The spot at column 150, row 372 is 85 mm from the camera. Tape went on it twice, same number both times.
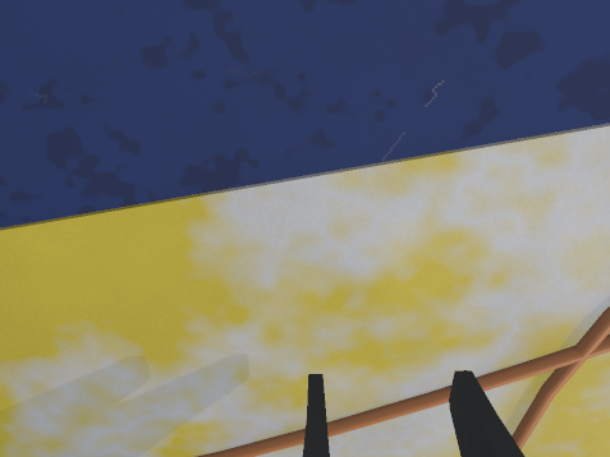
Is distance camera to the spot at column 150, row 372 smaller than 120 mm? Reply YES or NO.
YES.
